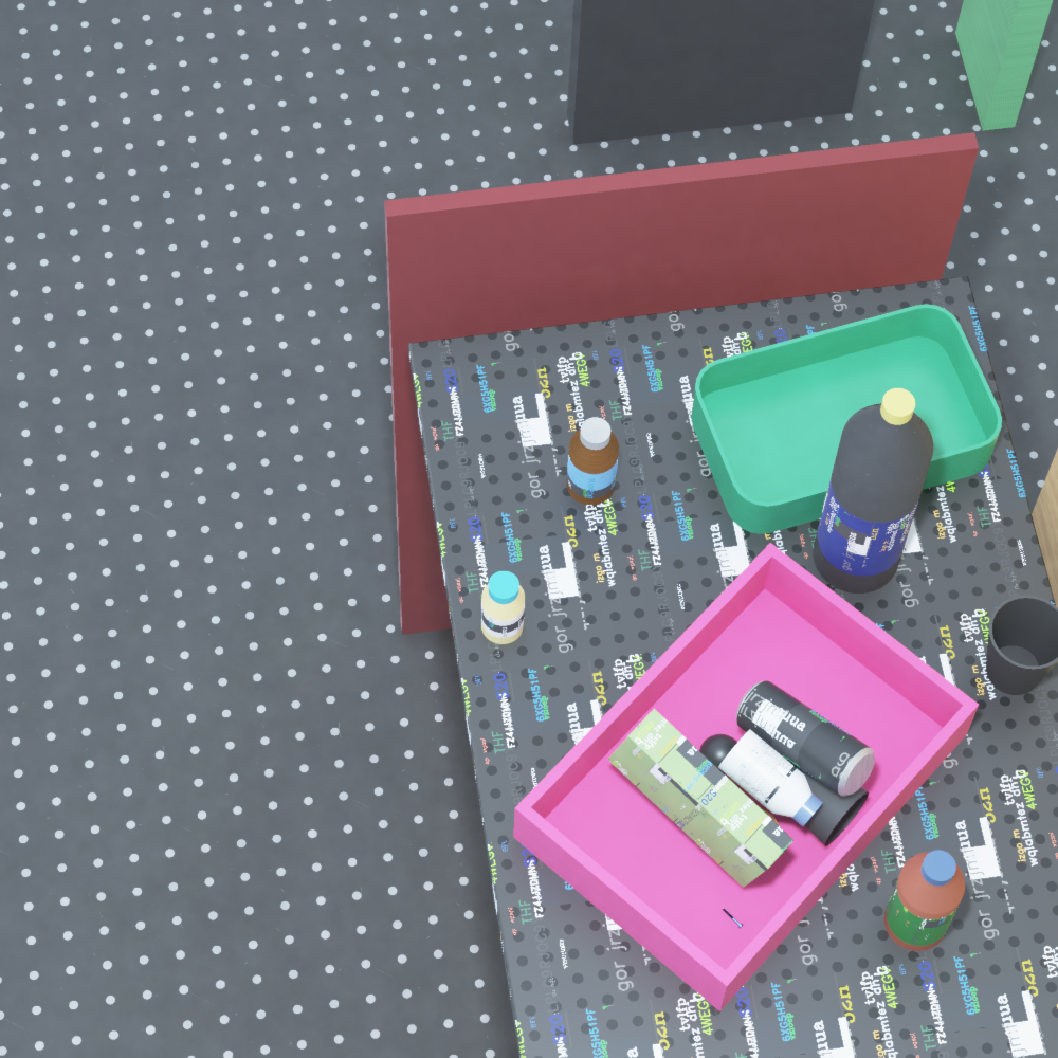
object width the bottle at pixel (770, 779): 0.04 m
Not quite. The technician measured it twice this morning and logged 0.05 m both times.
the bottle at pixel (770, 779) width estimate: 0.05 m
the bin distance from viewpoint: 3.28 m
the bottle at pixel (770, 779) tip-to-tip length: 0.11 m
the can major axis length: 0.16 m
